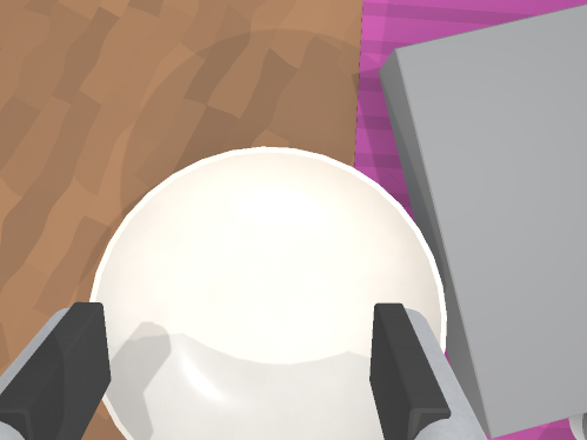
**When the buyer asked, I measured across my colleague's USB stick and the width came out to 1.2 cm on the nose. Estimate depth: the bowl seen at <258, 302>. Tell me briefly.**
The bowl seen at <258, 302> sits 33 cm from the camera.

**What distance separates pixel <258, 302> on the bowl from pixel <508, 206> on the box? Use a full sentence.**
A straight line from pixel <258, 302> on the bowl to pixel <508, 206> on the box would be 15 cm long.

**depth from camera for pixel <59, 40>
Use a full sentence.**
Seen from the camera, pixel <59, 40> lies at a depth of 33 cm.

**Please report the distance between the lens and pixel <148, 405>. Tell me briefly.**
The depth at pixel <148, 405> is 31 cm.

